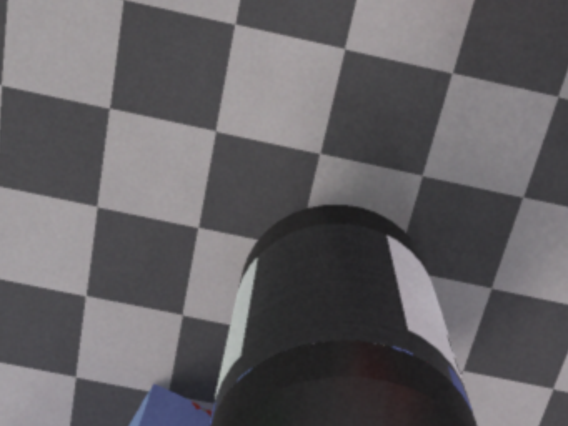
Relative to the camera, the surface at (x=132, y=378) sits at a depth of 241 millimetres.
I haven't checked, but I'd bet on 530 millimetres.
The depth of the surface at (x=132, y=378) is 241 millimetres.
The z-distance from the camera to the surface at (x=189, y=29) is 201 millimetres.
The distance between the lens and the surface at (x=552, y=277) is 222 millimetres.
